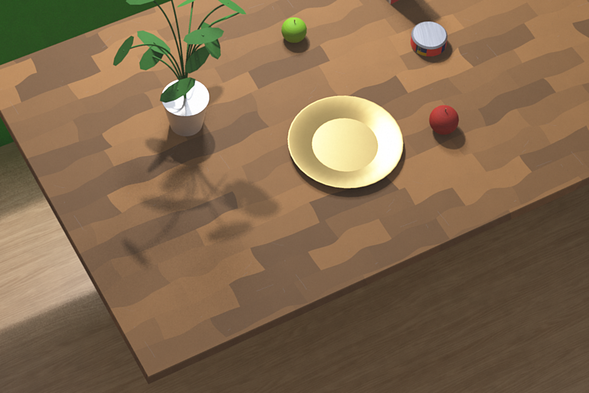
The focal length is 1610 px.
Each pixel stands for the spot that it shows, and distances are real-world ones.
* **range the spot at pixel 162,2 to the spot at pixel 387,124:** 0.93 metres
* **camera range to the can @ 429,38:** 3.75 metres
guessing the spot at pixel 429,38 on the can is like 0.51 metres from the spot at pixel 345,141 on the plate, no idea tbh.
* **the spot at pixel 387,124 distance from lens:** 3.63 metres
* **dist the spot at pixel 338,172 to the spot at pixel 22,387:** 1.02 metres
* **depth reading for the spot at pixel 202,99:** 3.55 metres
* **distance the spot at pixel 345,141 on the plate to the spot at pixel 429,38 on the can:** 0.35 metres
